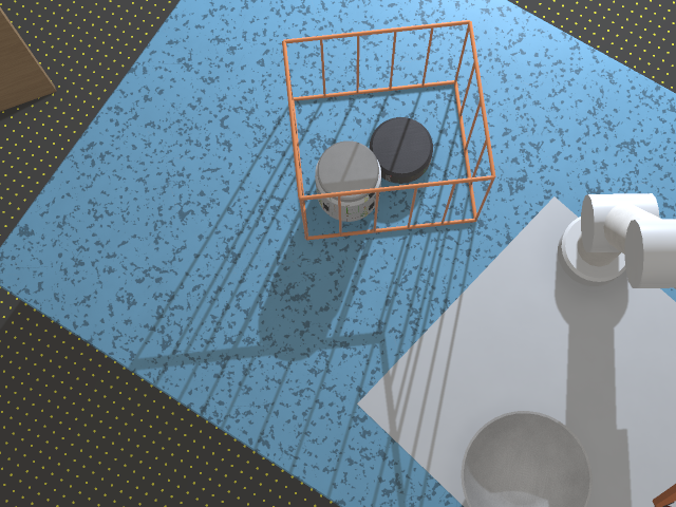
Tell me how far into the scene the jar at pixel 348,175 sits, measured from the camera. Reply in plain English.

The depth at the jar at pixel 348,175 is 4.3 feet.

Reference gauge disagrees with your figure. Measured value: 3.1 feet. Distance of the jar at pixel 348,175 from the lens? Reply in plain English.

The z-distance from the camera to the jar at pixel 348,175 is 3.1 feet.

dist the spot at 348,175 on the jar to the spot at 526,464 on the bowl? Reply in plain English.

The spot at 348,175 on the jar and the spot at 526,464 on the bowl are 1 foot apart.

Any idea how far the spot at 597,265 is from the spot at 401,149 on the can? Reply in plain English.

Going straight from the spot at 401,149 on the can to the spot at 597,265 covers 0.7 feet.

